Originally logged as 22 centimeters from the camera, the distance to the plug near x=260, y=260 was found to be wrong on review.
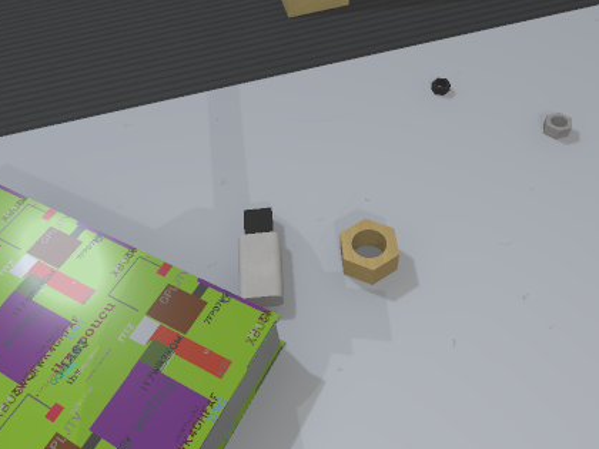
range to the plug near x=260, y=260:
26 centimeters
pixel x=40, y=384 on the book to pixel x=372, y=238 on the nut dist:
16 centimeters
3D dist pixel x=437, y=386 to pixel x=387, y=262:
6 centimeters
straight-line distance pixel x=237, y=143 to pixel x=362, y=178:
8 centimeters
